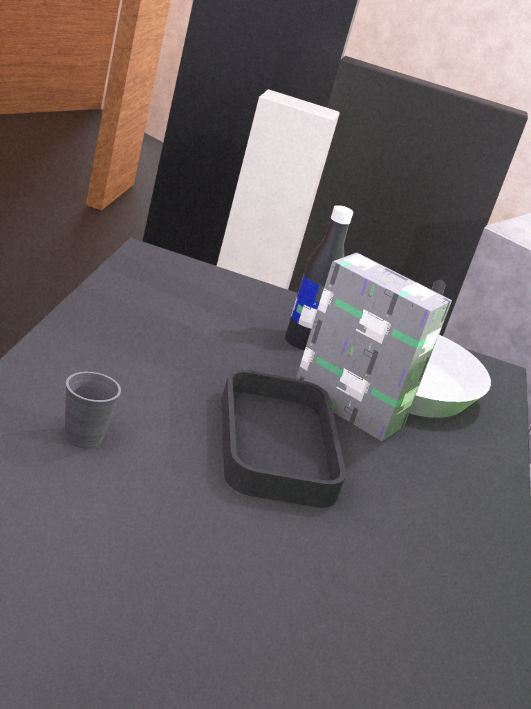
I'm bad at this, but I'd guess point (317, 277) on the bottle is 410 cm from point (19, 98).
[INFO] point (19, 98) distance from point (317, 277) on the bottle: 361.6 cm
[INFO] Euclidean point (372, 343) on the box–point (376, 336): 1.3 cm
